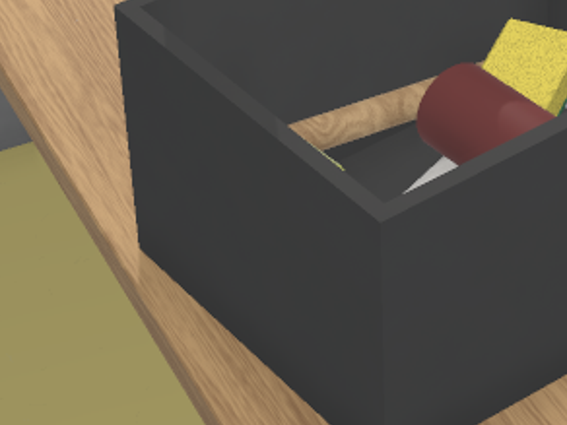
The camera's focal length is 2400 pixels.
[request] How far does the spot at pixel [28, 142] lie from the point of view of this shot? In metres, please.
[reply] That's 3.17 metres.
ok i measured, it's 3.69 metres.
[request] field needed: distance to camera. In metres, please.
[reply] Based on your figure, 3.69 metres.
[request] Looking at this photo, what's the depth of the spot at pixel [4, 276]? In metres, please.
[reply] 3.45 metres from the camera.
